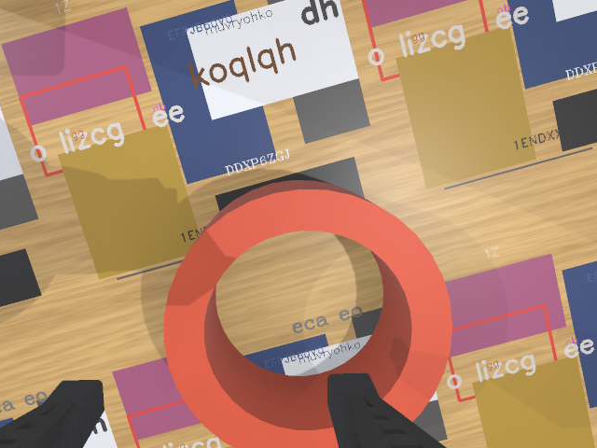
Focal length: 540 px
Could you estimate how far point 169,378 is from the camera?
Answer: 24.7 cm
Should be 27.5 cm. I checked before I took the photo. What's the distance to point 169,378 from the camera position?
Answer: 27.5 cm
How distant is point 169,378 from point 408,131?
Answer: 17.2 cm
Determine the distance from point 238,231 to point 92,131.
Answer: 9.8 cm
